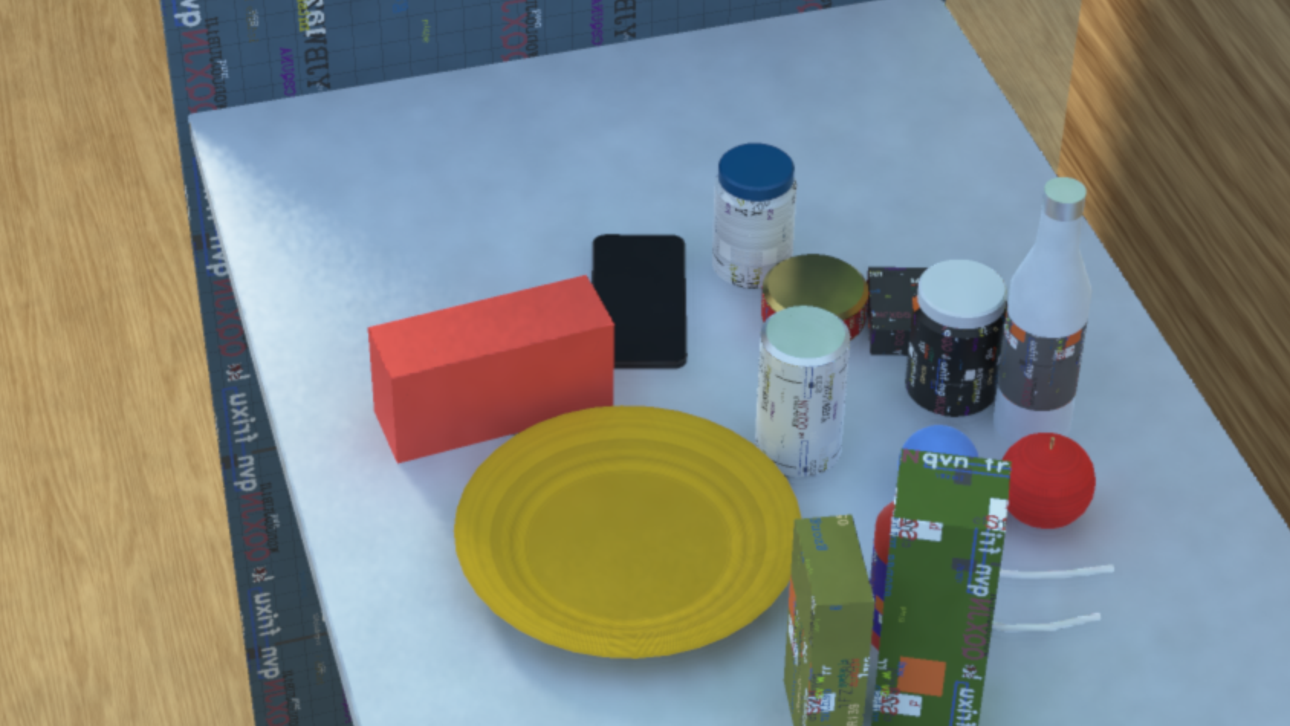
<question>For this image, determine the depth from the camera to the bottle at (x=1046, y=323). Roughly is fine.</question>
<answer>Approx. 2 m</answer>
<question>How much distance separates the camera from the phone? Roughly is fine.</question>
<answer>Approx. 2.2 m</answer>
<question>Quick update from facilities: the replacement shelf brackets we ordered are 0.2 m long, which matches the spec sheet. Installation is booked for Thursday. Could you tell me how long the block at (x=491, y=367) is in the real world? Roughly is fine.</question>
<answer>Approx. 0.2 m</answer>
